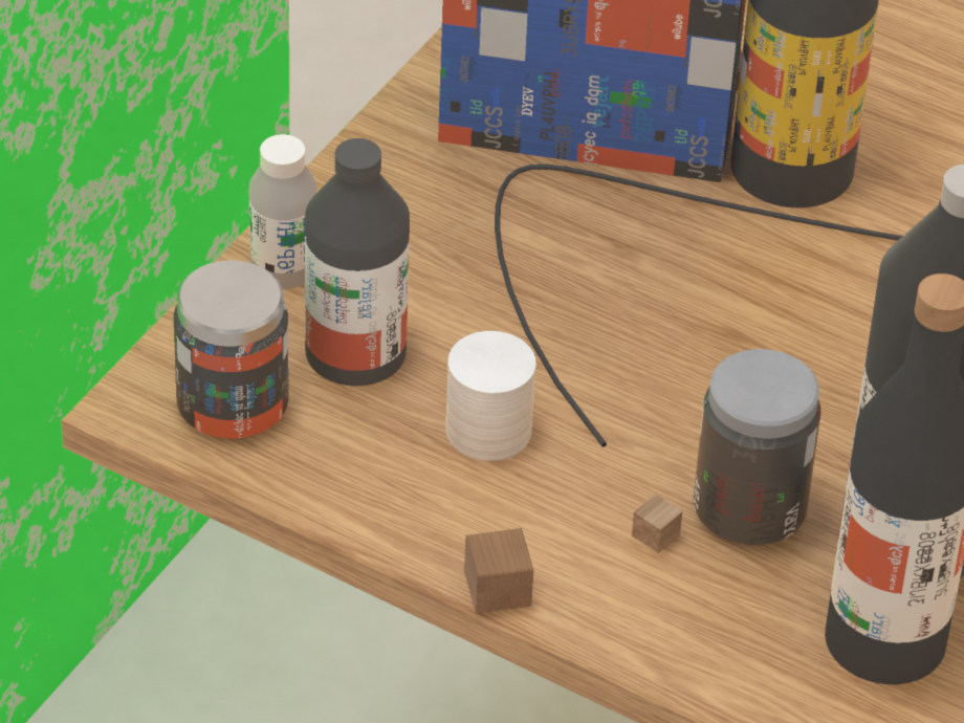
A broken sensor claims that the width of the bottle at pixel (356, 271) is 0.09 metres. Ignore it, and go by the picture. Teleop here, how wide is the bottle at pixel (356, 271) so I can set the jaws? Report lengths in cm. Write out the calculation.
Depth: about 238.6 cm
Edge pixels: (305, 262), (408, 262)
Apparent span = 408 - 305 = 103 px
Focal length: about 3640 px
Physical span = depth * apparent span / focal length = 238.6 * 103 / 3640 = 6.8 cm
